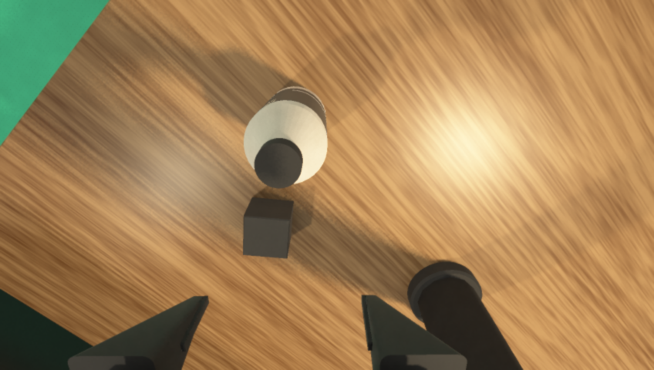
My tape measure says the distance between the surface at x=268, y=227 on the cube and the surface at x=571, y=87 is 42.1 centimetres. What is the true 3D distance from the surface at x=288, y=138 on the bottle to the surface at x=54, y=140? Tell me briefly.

36.8 centimetres

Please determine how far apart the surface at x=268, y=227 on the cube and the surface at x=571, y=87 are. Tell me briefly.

It comes to 42.1 centimetres.

